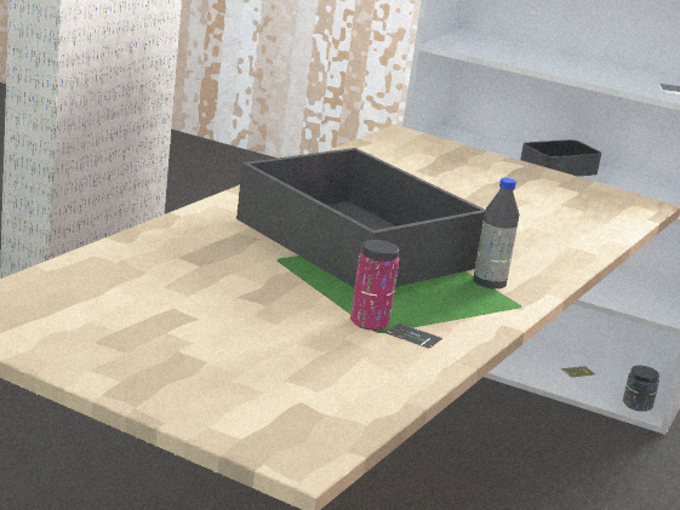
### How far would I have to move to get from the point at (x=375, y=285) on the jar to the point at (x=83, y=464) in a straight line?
1.15 m

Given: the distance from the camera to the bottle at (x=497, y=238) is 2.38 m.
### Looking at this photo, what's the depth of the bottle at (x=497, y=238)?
2.38 m

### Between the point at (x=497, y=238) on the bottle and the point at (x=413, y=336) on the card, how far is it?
0.3 m

